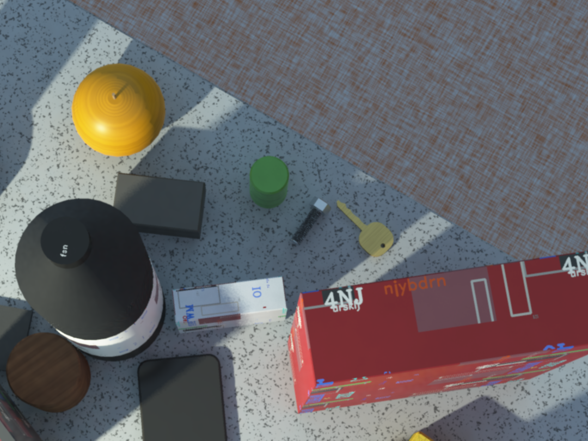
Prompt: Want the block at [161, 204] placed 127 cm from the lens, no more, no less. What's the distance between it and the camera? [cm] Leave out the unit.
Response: 112.8

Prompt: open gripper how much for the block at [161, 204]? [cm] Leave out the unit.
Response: 4.7

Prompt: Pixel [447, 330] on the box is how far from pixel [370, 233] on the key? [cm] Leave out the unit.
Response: 30.9

